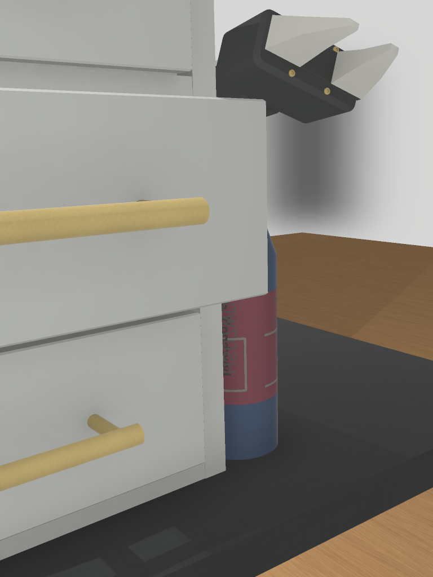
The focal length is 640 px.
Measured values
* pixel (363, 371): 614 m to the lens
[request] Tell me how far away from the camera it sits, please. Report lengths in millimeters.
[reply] I think there's been a mix-up: it looks like 614 mm, not 614 m.
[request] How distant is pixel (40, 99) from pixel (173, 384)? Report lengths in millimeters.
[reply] 188 mm.
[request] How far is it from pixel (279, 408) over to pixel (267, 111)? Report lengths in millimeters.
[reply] 244 mm.
